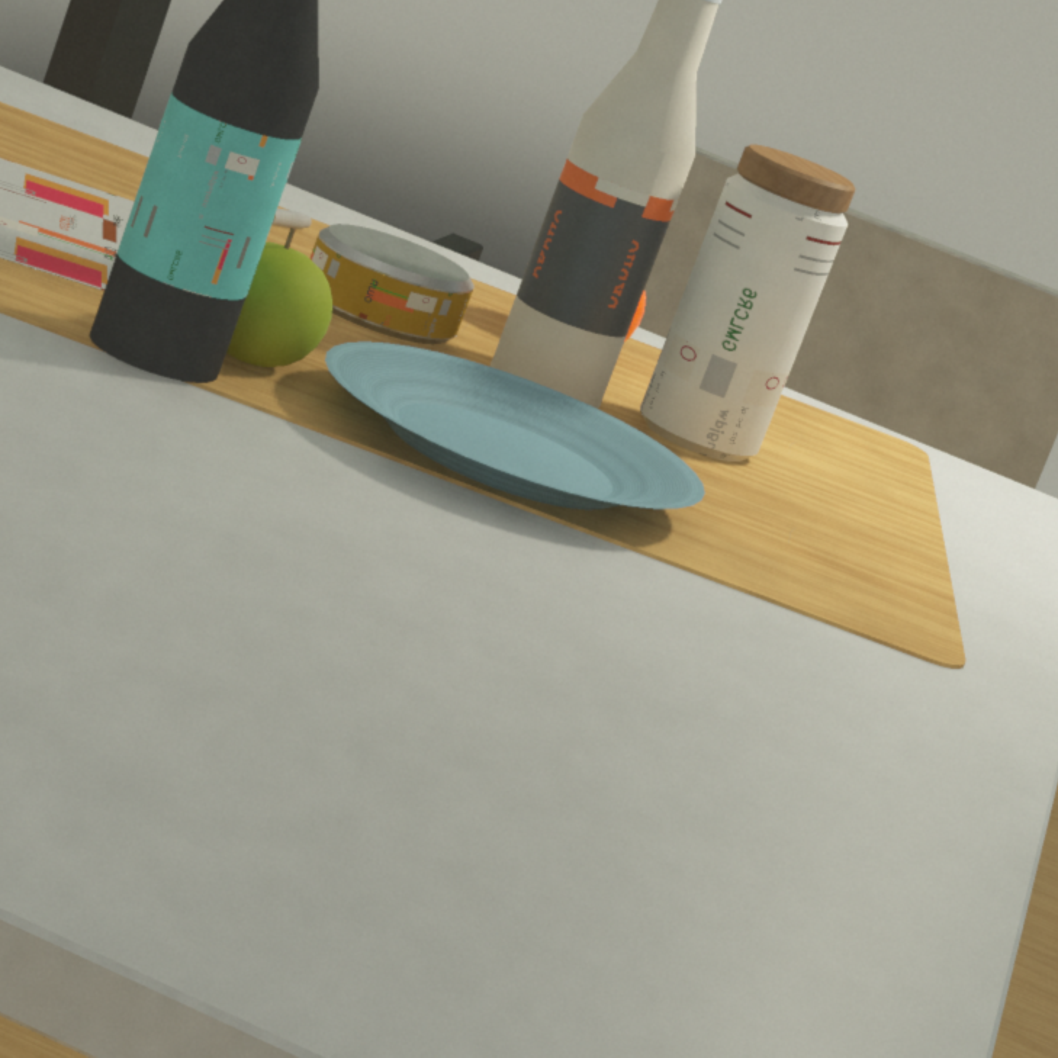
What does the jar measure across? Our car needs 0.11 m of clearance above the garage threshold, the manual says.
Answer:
The jar: about 0.06 m.
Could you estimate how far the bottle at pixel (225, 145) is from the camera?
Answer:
1.35 m, roughly.
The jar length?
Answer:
Somewhere around 0.16 m.
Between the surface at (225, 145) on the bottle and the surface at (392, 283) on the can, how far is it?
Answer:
It comes to 0.25 m.
